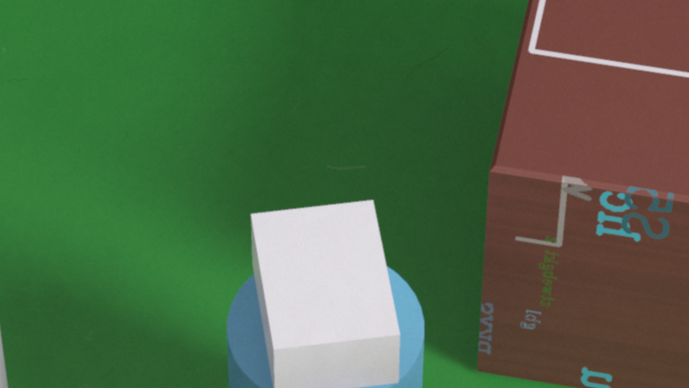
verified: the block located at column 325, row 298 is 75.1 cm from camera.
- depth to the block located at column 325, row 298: 75.1 cm
